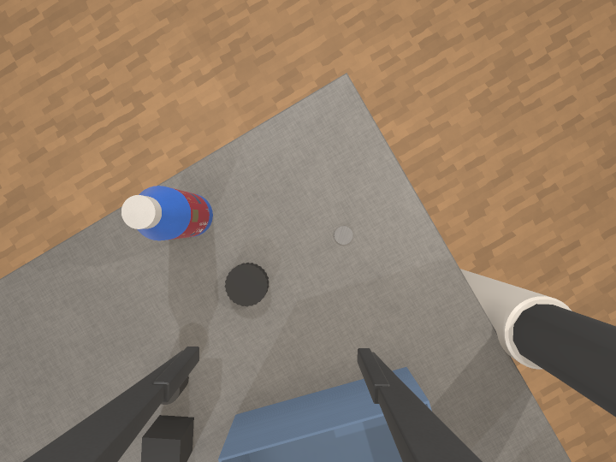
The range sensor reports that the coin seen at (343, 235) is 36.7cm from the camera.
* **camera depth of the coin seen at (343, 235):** 36.7cm
